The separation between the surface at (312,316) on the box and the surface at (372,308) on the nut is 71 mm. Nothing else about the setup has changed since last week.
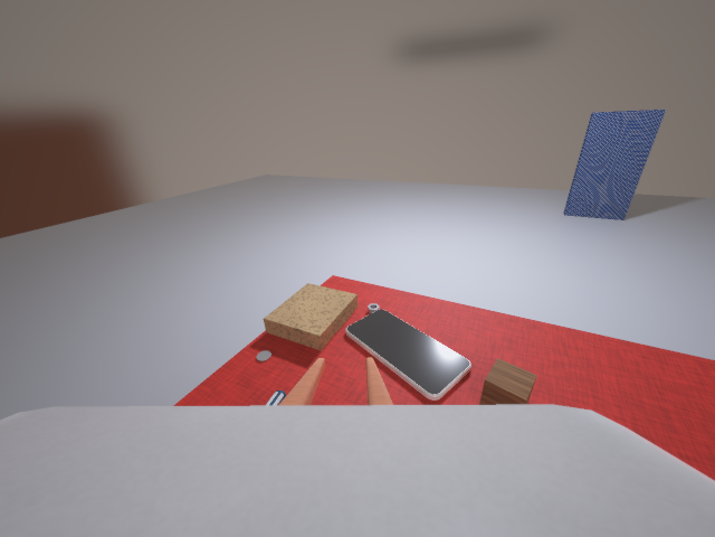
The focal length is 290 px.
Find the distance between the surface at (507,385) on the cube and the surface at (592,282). 1415 mm
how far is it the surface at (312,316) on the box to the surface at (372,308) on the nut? 71 mm
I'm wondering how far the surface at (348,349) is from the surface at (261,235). 1858 mm
